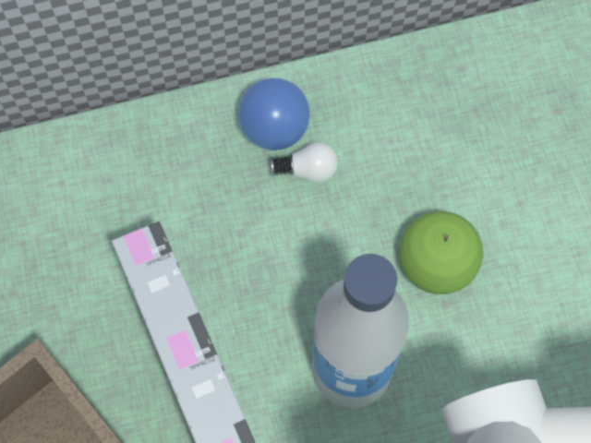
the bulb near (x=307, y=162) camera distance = 913 millimetres.
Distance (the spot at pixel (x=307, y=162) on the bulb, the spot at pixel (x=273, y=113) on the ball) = 47 millimetres.
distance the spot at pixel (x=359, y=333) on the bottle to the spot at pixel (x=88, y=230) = 293 millimetres.
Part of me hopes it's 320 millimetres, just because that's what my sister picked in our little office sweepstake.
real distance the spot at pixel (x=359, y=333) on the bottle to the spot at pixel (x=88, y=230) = 293 millimetres.
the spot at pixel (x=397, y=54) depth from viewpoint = 975 millimetres.
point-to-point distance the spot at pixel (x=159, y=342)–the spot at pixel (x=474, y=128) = 322 millimetres.
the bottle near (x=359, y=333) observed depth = 719 millimetres.
